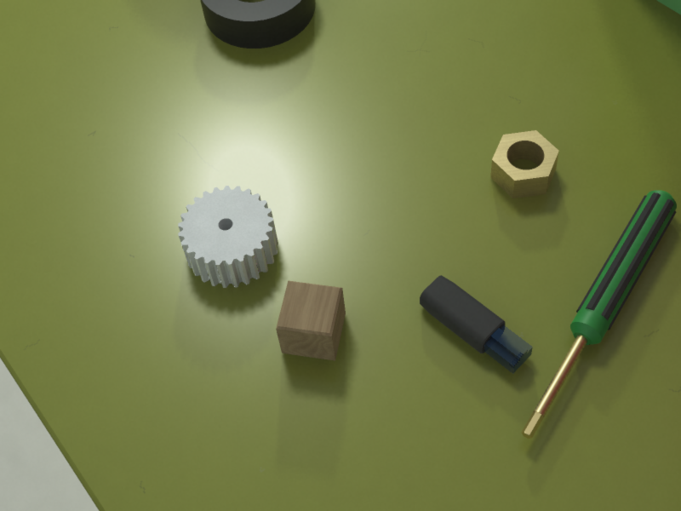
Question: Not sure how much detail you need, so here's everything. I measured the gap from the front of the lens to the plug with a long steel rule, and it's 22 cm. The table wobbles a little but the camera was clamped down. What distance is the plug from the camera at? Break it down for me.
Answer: Depth = 22.0 cm (from the question)
Answer: 22.0 cm
